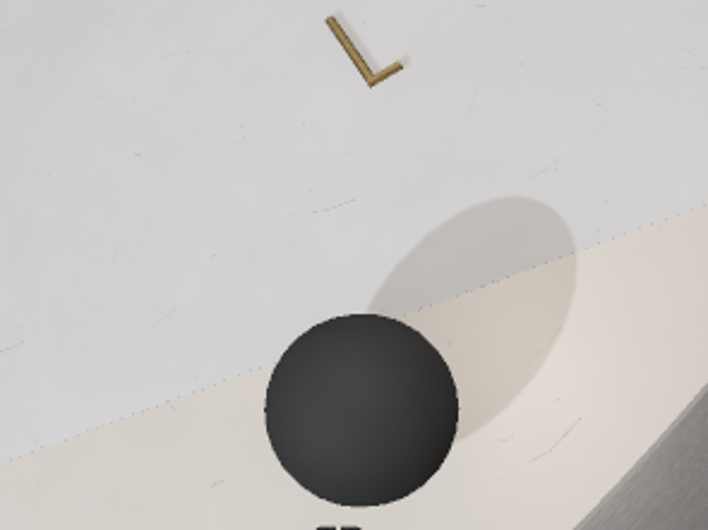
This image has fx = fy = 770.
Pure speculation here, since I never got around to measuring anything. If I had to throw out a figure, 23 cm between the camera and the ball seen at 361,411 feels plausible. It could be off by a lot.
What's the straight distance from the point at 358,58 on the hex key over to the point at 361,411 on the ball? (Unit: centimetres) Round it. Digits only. 15
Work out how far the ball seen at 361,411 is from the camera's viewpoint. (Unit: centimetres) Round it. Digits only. 20
